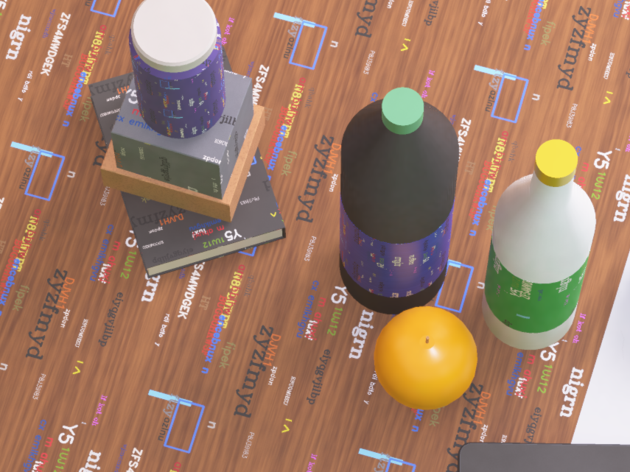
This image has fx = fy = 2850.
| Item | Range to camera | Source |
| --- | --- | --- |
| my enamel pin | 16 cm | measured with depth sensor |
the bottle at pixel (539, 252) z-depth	212 cm
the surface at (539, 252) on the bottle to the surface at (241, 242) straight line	30 cm
